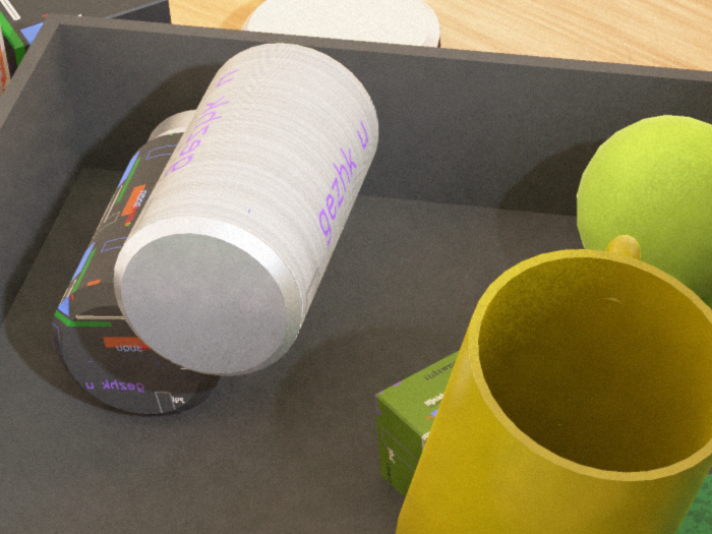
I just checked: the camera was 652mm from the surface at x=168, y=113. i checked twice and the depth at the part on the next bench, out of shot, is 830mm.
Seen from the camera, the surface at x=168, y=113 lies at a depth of 652mm.
